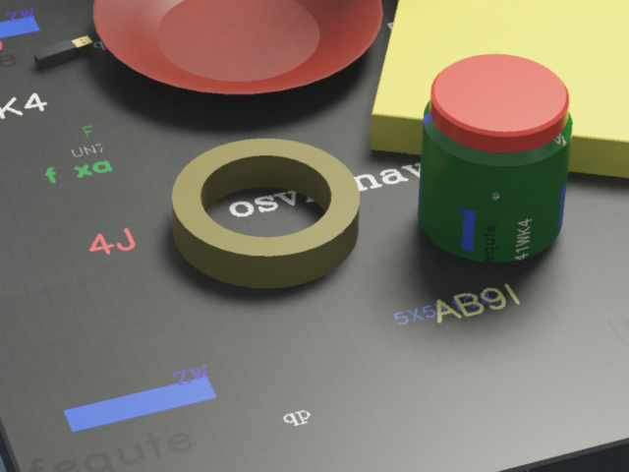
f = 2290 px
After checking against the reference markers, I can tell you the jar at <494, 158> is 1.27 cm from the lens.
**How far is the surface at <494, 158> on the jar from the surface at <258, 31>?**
About 0.27 m

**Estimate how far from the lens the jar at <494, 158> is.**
That 1.27 cm doesn't fit this picture. I'd estimate 1.27 m.

